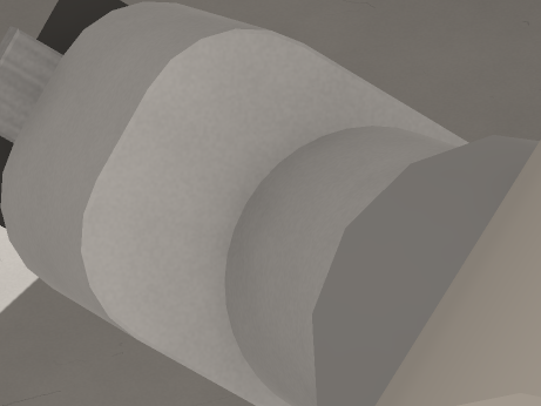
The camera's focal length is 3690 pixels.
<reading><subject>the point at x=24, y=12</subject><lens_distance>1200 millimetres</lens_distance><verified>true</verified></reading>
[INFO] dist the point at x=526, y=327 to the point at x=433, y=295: 66 millimetres
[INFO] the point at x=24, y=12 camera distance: 1200 millimetres
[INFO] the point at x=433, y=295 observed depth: 556 millimetres
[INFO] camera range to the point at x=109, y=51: 688 millimetres
